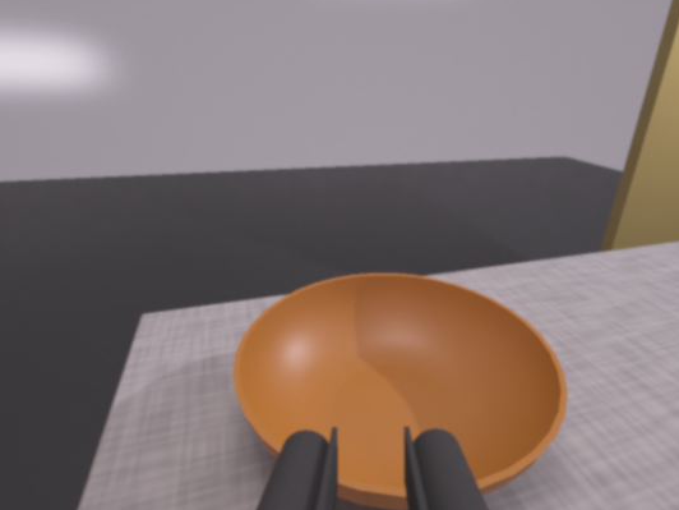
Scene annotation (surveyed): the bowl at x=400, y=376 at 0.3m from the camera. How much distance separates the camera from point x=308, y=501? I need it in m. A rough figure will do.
0.09m
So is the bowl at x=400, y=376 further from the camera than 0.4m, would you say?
no
